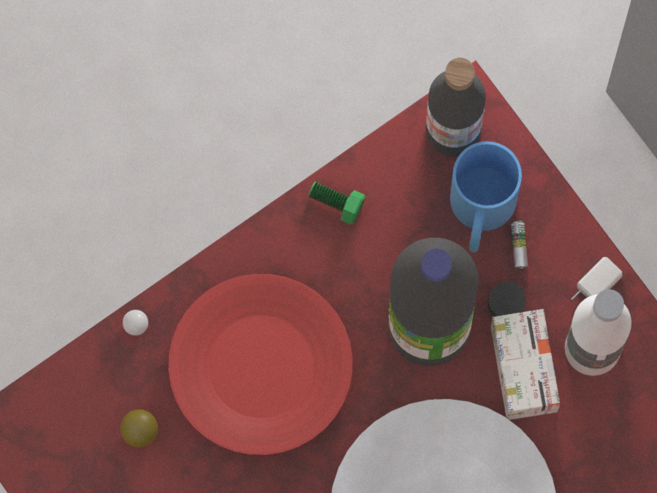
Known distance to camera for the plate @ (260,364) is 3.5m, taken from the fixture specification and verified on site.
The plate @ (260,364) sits 3.5m from the camera.
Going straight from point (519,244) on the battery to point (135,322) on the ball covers 0.4m.
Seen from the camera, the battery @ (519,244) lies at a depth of 3.5m.
